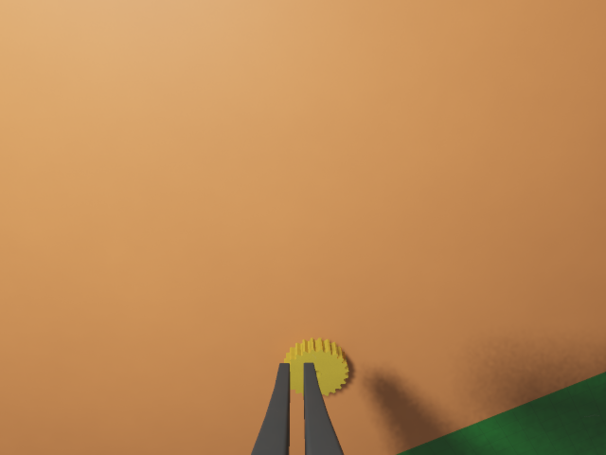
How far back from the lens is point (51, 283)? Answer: Around 20.5 cm.
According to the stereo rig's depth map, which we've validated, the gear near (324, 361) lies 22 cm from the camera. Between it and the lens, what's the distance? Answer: 22 cm.
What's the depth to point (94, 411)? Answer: Around 24.6 cm.
